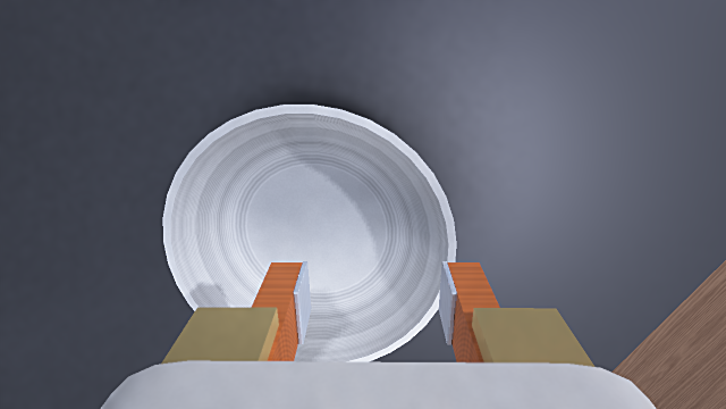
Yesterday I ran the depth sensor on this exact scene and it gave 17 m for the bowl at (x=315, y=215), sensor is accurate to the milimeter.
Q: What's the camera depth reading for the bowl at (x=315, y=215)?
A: That 17 m doesn't fit this picture. I'd estimate 17.2 cm.
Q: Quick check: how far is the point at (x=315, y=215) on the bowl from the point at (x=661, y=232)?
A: ~14.7 cm
